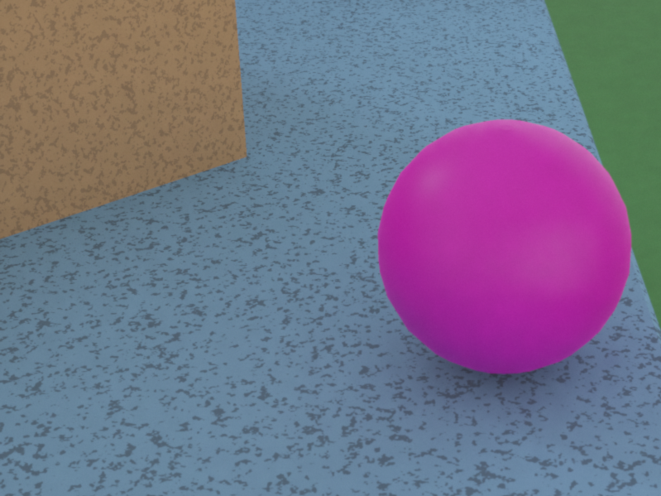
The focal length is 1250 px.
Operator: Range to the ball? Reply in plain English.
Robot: The ball sits about 0.253 metres away.
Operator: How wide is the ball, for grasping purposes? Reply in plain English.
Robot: I'd put it at 0.055 metres.
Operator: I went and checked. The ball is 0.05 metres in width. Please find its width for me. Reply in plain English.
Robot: According to the information above, 0.05 metres.
